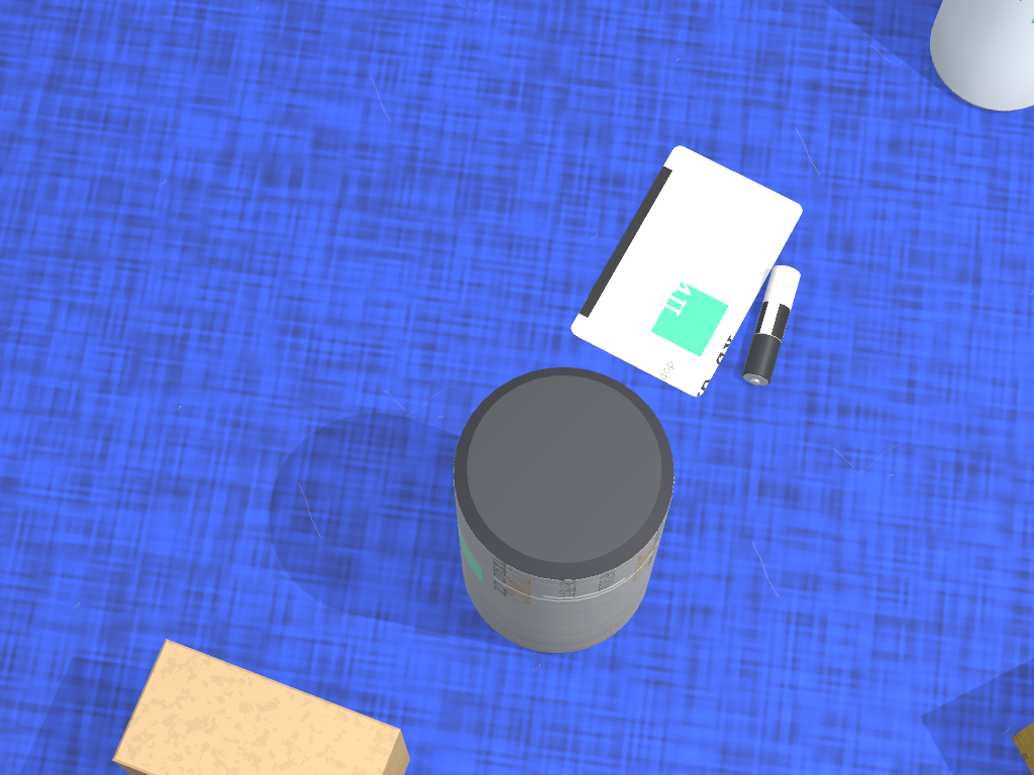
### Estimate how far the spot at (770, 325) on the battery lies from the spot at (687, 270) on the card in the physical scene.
0.039 meters

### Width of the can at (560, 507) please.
0.063 meters

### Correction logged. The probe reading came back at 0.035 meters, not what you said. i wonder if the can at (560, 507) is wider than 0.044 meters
No

